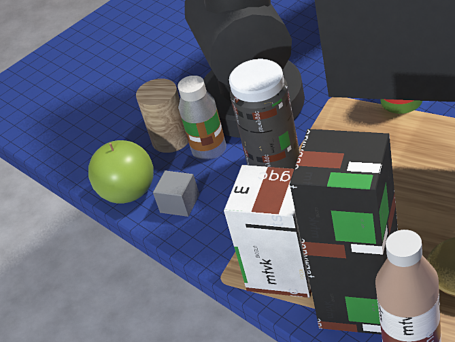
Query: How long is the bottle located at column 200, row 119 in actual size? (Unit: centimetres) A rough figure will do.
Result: It measures roughly 10 centimeters.
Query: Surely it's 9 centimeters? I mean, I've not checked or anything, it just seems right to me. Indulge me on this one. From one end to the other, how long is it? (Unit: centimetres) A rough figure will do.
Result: Somewhere around 10 centimeters.
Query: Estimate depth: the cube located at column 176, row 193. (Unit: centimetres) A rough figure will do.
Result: The cube located at column 176, row 193 sits about 104 centimeters away.
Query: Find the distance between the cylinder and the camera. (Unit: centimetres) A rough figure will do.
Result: Close to 110 centimeters.
